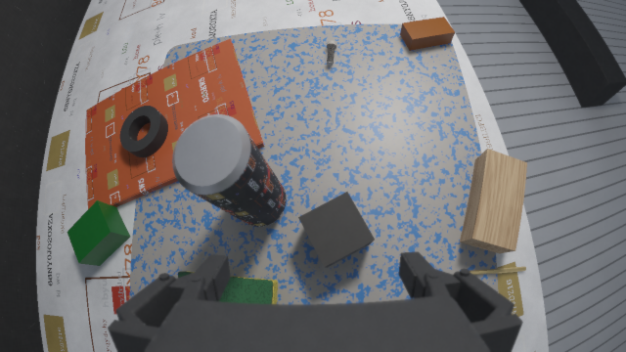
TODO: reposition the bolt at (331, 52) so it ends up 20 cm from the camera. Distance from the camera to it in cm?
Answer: 34.2 cm
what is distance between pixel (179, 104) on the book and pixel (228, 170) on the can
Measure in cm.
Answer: 21.7 cm
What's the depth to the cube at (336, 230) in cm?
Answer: 24.5 cm
